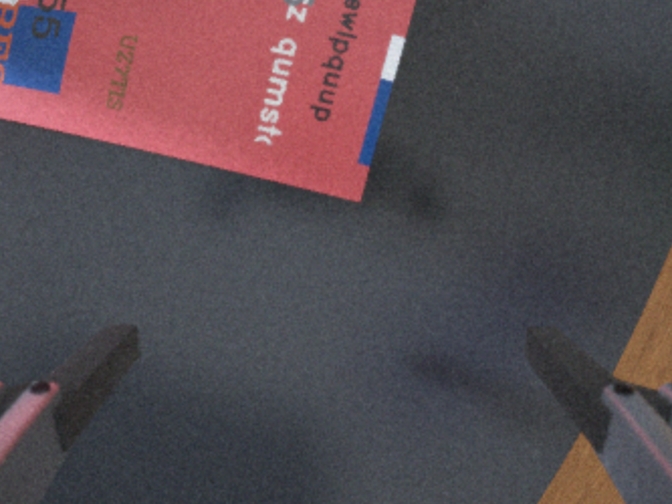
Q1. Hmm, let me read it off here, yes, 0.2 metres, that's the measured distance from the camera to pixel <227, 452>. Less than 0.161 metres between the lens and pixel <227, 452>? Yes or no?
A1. no

